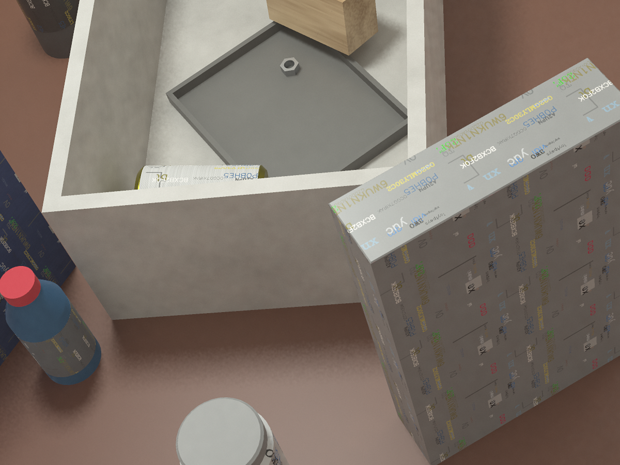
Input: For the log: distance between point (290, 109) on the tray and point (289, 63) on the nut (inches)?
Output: It's about 2.1 in.
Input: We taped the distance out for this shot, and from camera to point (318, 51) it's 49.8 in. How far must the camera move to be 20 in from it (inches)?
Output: That comes to 29.8 in.
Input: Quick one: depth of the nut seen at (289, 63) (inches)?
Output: 49.6 in.
